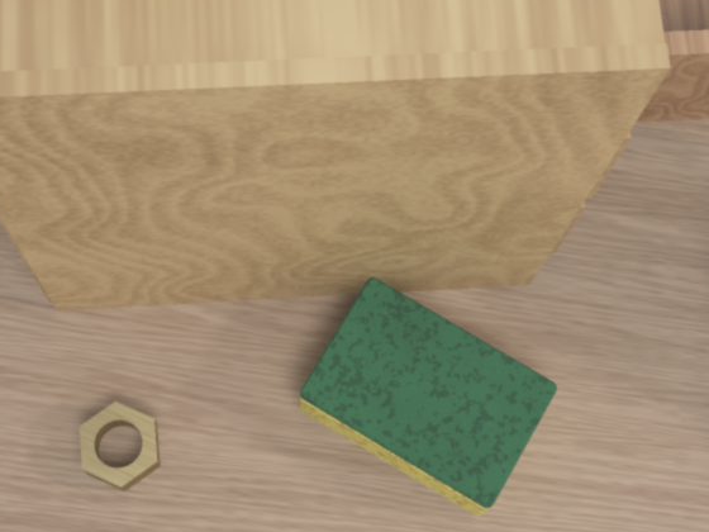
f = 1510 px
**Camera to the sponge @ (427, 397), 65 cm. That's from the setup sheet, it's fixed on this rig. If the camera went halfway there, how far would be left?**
32.5 cm

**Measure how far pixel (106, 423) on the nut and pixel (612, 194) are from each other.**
25.8 cm

